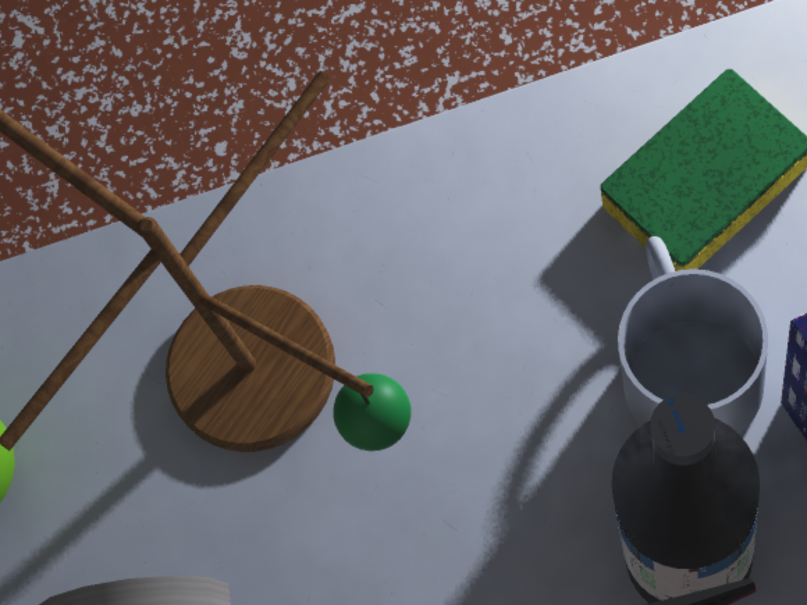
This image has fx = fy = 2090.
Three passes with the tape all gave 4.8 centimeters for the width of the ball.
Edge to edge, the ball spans 4.8 centimeters.
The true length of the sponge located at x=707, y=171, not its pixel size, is 13.7 centimeters.
